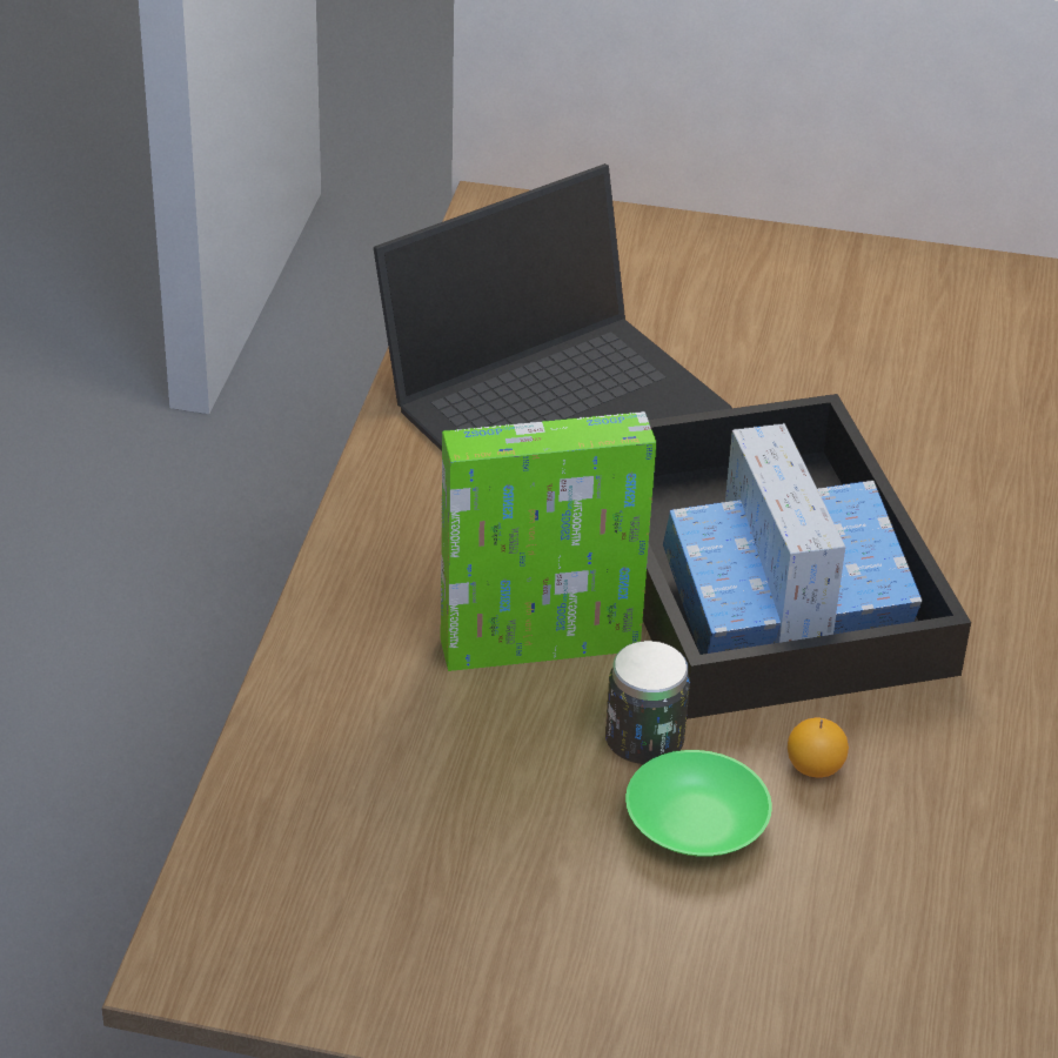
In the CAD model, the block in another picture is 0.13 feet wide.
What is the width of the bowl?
0.5 feet
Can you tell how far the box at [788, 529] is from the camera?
8.5 feet
